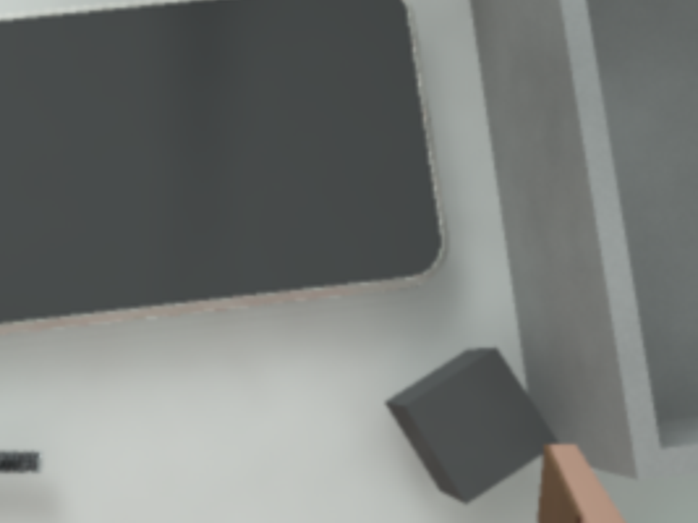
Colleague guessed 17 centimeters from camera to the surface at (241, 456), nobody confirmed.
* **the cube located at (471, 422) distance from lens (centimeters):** 21
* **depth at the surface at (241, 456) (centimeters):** 22
